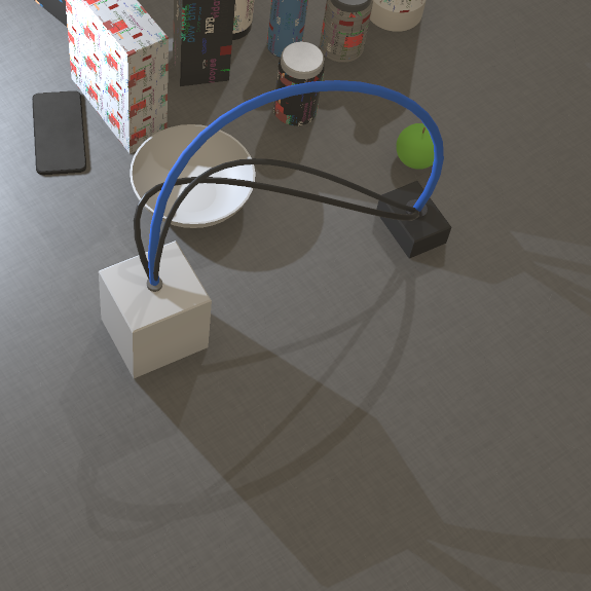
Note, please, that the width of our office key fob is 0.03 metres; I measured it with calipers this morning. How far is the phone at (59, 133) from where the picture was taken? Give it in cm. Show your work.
True size ~ 7.1 cm
Endpoints: (34, 134), (84, 131)
Size in the image = sqrt((84 - 34)**2 + (134 - 131)**2) = 50 px
Focal length ~ 1270 px
Distance from the camera = focal length * true size / size in the image = 1270 * 7.1 / 50 = 180.3 cm
